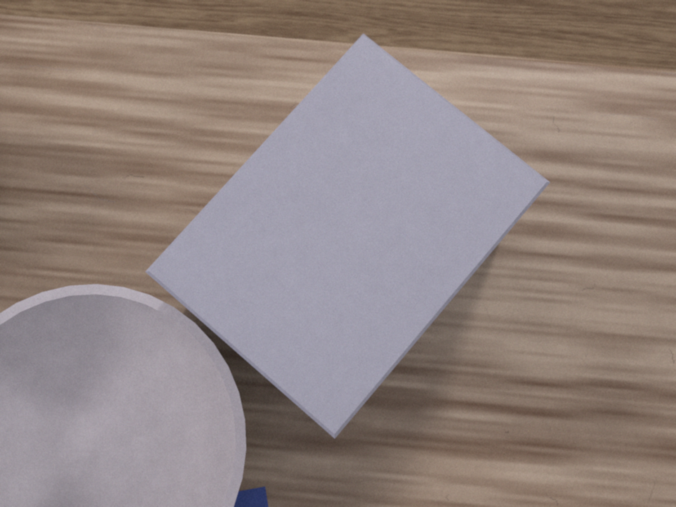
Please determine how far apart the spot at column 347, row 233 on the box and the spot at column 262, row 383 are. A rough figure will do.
8 cm

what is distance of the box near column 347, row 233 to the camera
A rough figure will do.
21 cm

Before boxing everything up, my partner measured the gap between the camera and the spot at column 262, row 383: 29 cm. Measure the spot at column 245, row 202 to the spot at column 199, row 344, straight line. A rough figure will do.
6 cm

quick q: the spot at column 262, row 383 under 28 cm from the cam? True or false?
false

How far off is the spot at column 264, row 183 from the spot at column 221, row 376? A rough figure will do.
6 cm

